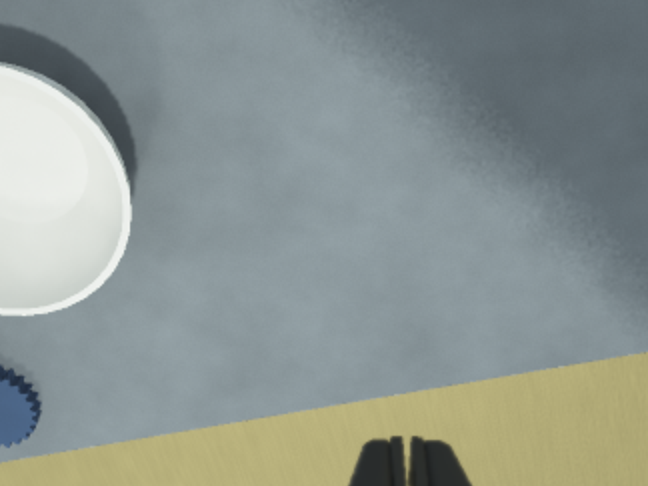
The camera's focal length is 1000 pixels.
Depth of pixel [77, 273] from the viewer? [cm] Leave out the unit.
41
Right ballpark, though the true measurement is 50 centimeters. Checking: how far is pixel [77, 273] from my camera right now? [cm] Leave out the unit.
50
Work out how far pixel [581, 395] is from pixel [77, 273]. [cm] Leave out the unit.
125
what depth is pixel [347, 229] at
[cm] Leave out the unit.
52
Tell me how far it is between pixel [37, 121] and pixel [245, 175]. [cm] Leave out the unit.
10
